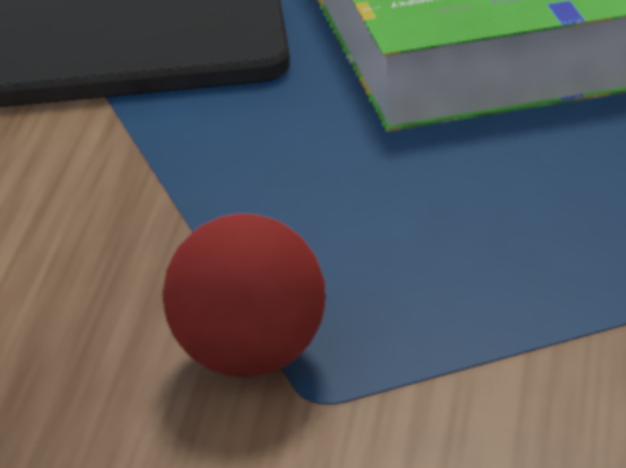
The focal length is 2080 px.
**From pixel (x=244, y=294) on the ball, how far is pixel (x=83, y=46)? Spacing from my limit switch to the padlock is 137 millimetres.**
204 millimetres

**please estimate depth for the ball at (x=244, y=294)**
522 millimetres

